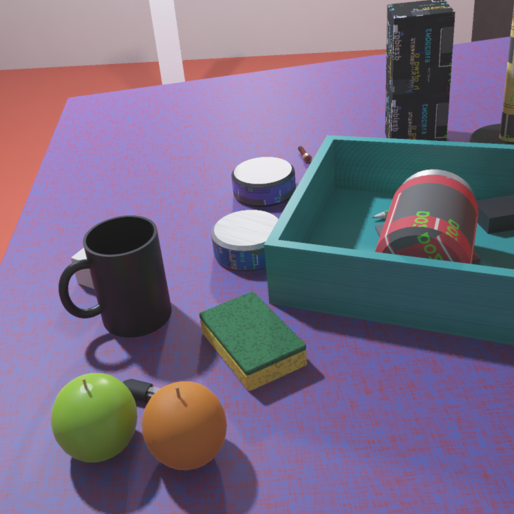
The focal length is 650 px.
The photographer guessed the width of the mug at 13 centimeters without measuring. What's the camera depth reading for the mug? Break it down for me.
Actual size ≈ 10.6 cm
Opposite edges: (58, 289), (163, 270)
Size in pixels = √((163 − 58)² + (289 − 270)²) = 107 px
Depth = focal length × actual size ÷ size in pixels = 650 × 10.6 ÷ 107 = 64.4 cm
